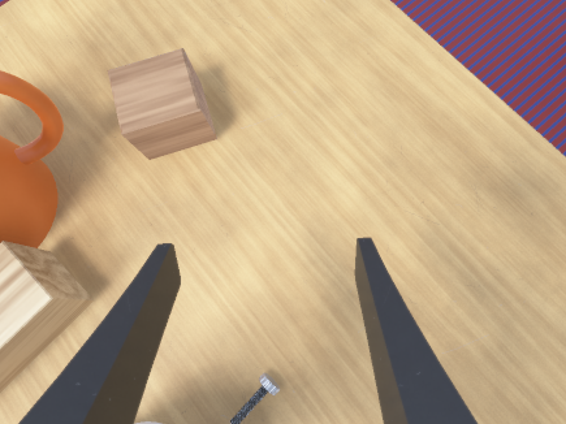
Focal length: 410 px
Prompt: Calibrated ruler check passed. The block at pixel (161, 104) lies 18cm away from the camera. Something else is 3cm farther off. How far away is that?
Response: Going by the figure you gave, it's 21cm.

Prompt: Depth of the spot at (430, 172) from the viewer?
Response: It's 19.7cm away.

